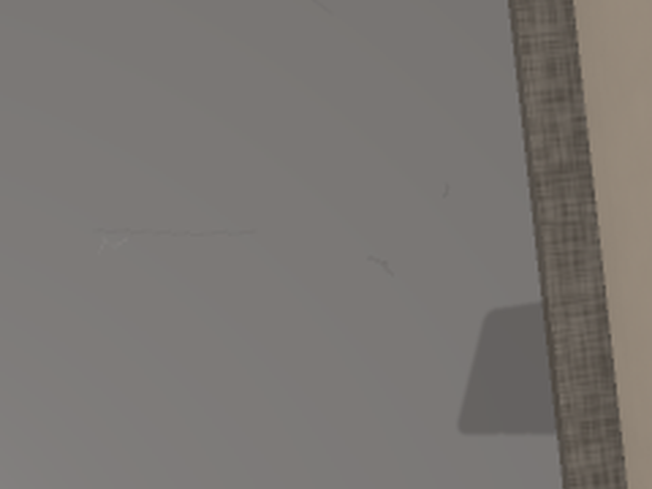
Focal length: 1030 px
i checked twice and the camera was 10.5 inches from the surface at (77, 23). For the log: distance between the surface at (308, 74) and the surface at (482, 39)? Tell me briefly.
Straight line: 1.9 inches.
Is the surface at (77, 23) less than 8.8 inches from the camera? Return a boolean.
False
